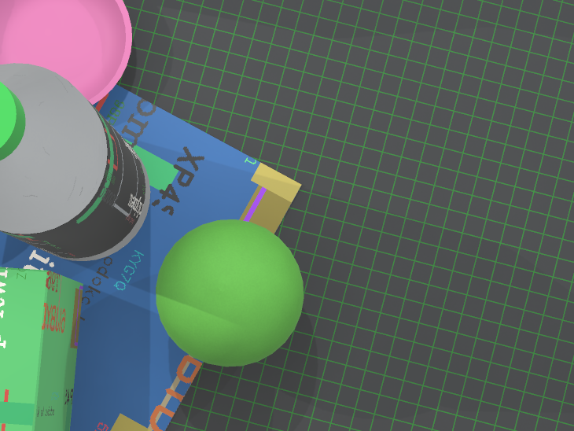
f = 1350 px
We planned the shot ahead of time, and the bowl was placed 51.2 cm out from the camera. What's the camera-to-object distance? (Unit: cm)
51.2 cm.

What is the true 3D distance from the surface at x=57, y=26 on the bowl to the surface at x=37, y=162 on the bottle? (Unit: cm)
Around 14 cm.

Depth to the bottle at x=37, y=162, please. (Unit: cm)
Around 38.7 cm.

